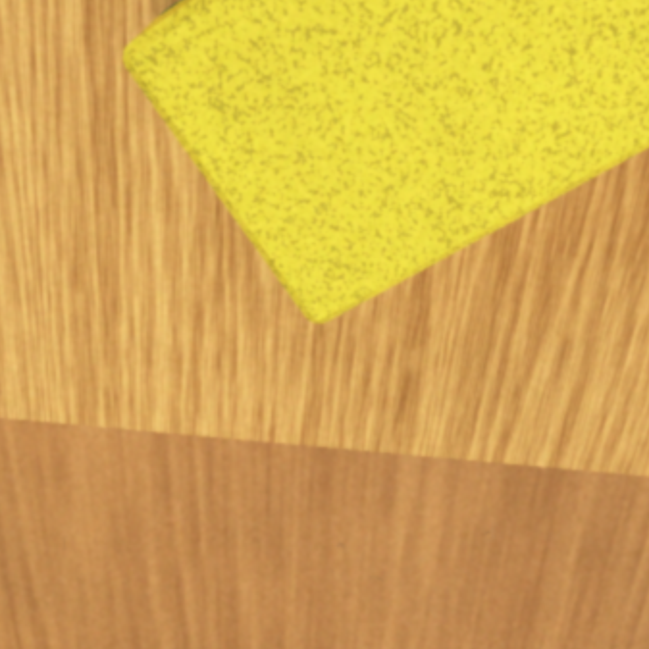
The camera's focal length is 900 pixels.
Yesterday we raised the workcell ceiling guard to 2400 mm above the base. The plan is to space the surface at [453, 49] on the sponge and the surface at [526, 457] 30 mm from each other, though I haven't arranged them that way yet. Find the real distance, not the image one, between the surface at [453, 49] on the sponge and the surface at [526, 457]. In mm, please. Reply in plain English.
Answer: As the crow flies, the surface at [453, 49] on the sponge to the surface at [526, 457] is 123 mm.
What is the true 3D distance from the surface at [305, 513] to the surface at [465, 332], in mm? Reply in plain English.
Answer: Measured in 3D, the distance from the surface at [305, 513] to the surface at [465, 332] is 72 mm.
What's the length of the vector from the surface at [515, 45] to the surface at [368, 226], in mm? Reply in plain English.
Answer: The surface at [515, 45] and the surface at [368, 226] are 42 mm apart.
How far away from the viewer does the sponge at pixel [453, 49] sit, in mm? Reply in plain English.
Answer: The camera sees the sponge at pixel [453, 49] at a depth of 160 mm.
